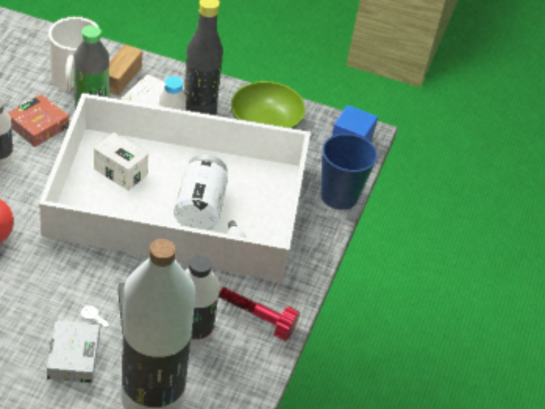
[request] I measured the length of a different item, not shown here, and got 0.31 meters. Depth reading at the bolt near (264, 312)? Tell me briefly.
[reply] Depth: 1.59 meters.
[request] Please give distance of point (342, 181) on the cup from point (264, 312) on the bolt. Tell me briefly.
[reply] Estimated: 0.27 meters.
